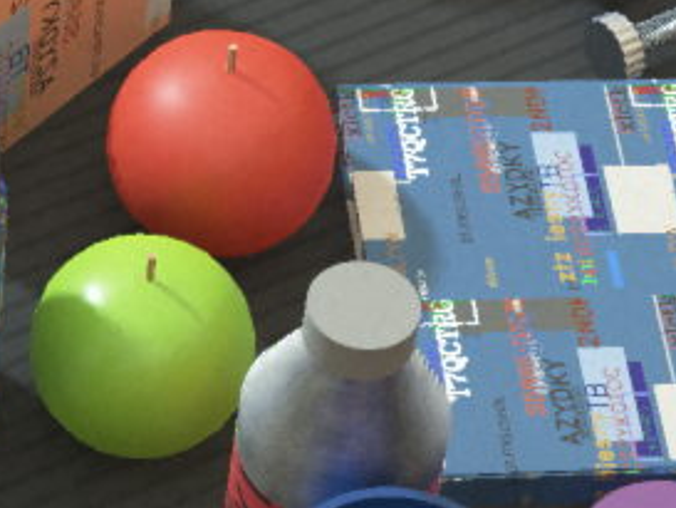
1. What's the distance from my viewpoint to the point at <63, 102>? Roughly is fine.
approximately 1.18m
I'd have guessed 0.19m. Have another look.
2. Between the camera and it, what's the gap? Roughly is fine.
approximately 1.18m
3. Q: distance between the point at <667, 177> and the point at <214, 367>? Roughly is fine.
approximately 0.19m
